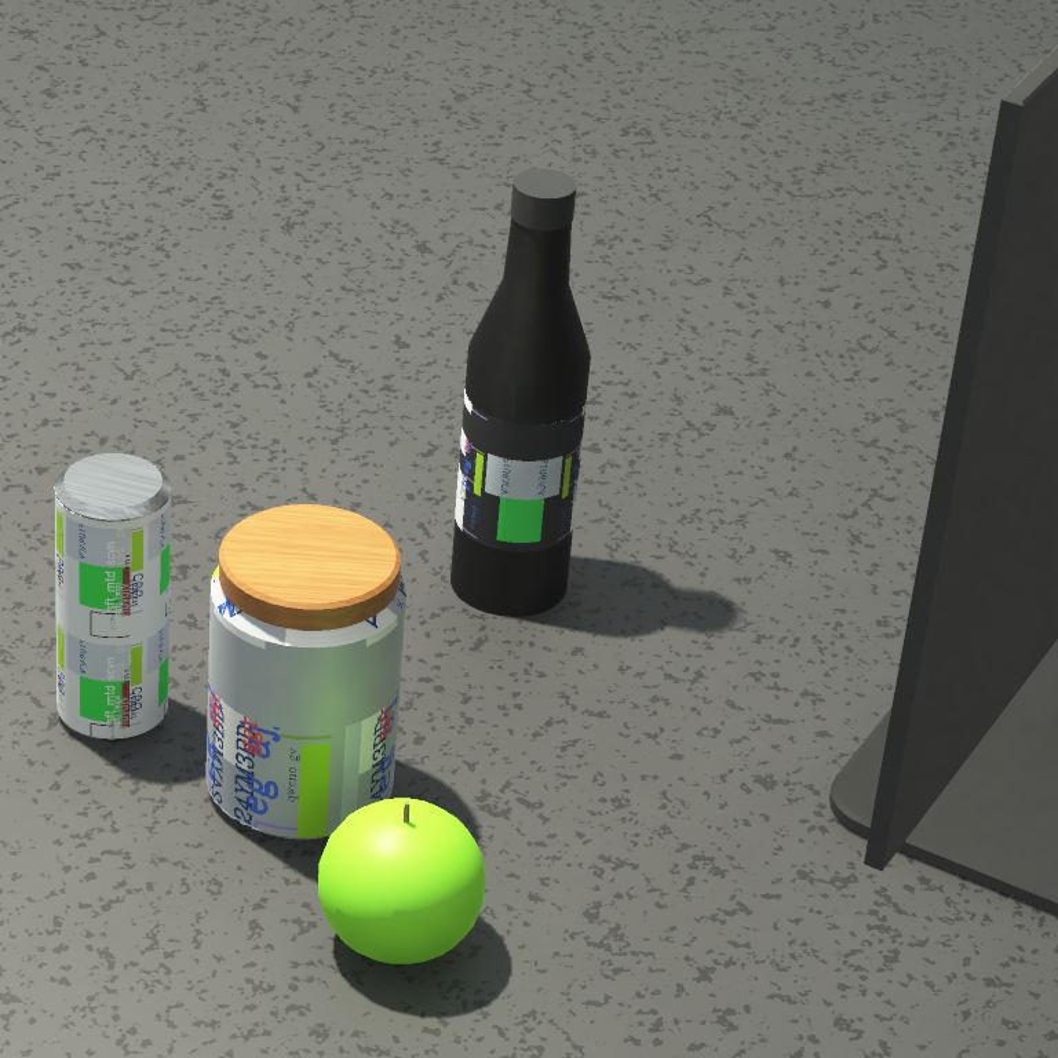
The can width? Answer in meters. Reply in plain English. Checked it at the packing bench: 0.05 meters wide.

In reality, the can is 0.05 meters wide.

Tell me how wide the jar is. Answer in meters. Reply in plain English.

The physical width of the jar comes out to 0.08 meters.

